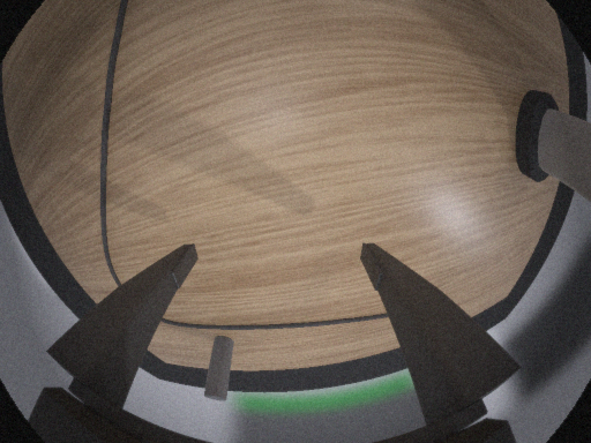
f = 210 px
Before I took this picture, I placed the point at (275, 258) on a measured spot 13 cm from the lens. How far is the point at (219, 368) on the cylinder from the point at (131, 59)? 24.3 cm
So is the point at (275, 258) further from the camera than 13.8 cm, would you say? no
